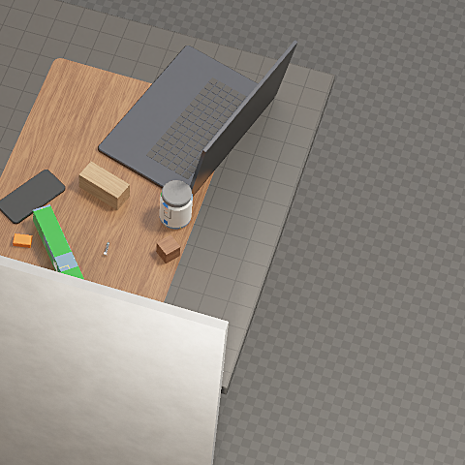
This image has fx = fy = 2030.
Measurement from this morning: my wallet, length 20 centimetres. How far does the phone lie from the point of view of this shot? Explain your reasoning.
Physical size ≈ 14.5 cm
Edge pixels: (4, 214), (57, 178)
Size in pixels = √((57 - 4)² + (214 - 178)²) = 64 px
Distance from the camera = focal length × physical size / size in pixels = 2030 × 14.5 / 64 = 459.9 cm
